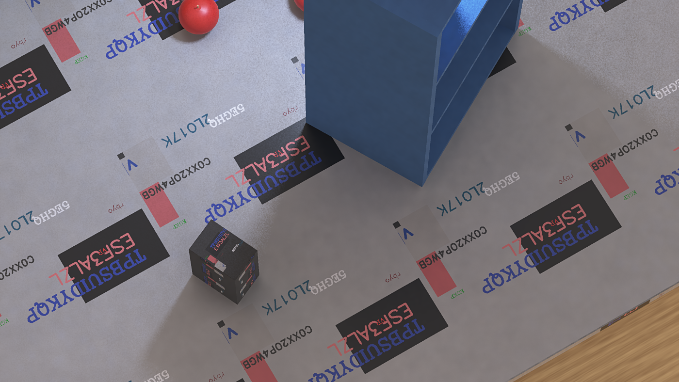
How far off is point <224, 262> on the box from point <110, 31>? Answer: ~0.51 m
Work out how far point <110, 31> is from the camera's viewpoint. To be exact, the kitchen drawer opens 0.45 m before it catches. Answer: ~5.19 m
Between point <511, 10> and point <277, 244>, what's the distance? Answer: ~0.54 m
